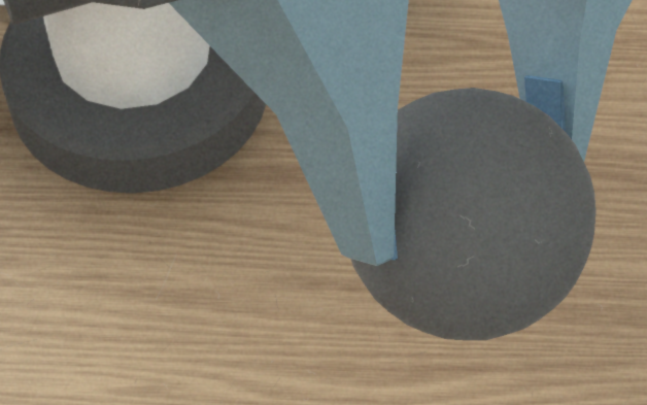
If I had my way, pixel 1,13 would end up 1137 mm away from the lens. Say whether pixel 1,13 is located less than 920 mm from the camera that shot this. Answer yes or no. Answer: yes
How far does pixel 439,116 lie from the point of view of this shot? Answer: Approximately 245 mm.
